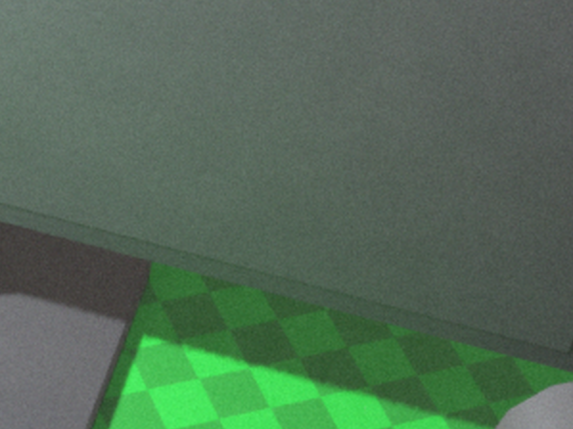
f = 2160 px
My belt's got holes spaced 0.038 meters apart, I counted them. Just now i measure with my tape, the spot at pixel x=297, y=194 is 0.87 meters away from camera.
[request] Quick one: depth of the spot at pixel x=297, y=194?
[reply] 0.87 meters
